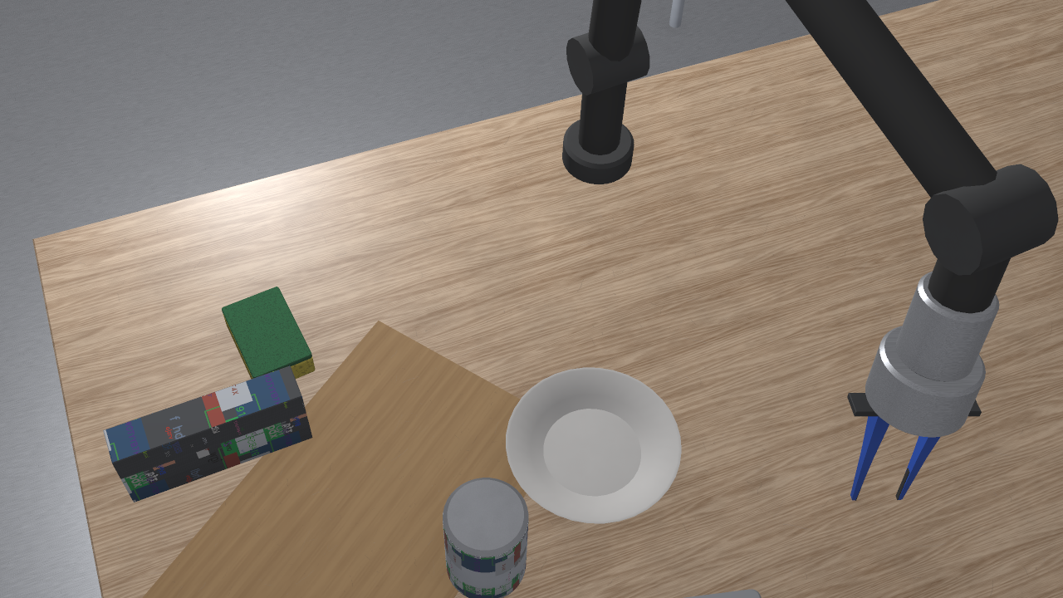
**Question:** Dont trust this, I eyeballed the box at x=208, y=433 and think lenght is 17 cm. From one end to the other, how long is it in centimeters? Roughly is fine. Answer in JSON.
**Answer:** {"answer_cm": 18}

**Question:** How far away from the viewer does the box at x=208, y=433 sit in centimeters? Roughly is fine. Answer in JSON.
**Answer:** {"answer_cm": 111}

